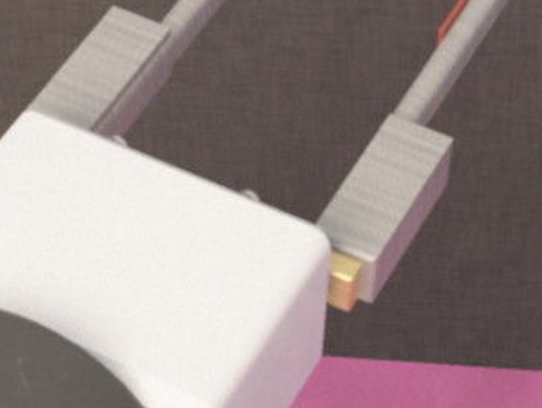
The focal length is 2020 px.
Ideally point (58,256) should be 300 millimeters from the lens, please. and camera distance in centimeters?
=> 43 centimeters.
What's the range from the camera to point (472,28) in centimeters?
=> 50.6 centimeters.
